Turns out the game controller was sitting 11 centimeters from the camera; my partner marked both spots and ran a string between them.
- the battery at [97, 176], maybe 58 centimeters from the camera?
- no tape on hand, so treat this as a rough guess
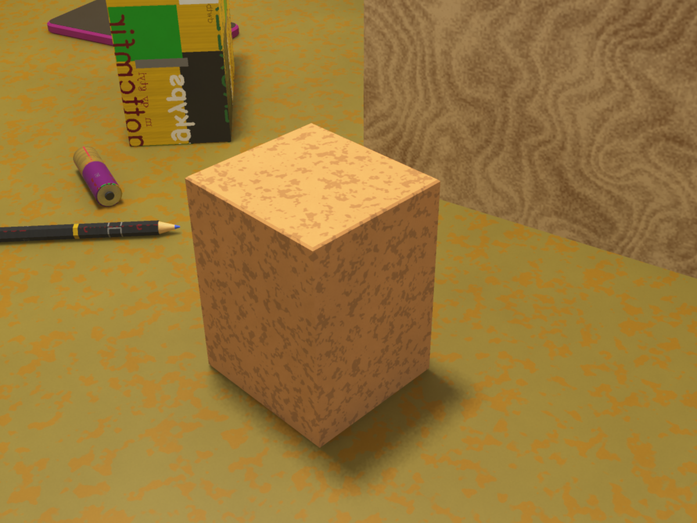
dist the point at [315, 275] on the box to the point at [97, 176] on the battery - 23.4 centimeters
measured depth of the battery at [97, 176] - 47.6 centimeters
